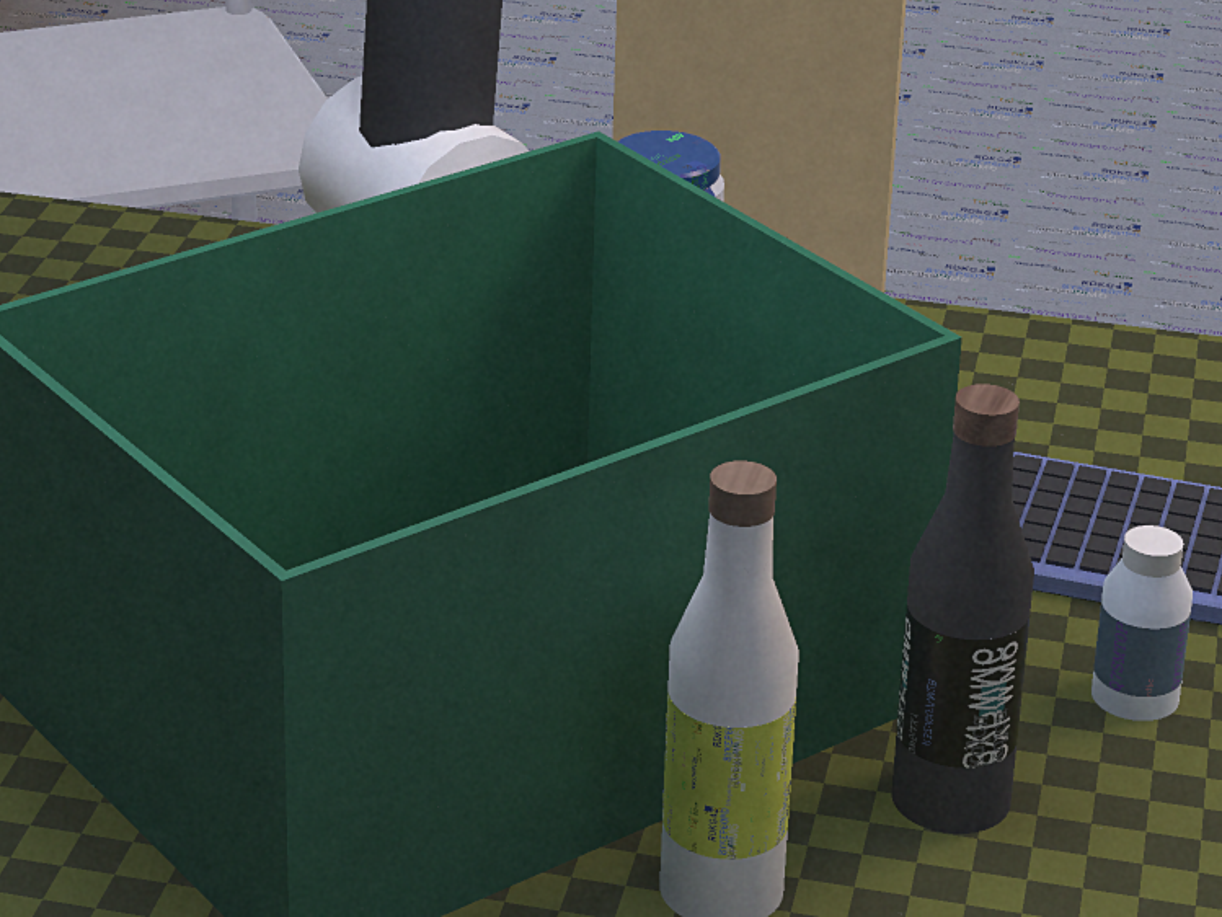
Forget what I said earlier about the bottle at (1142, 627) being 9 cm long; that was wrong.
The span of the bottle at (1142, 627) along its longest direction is 10 cm.
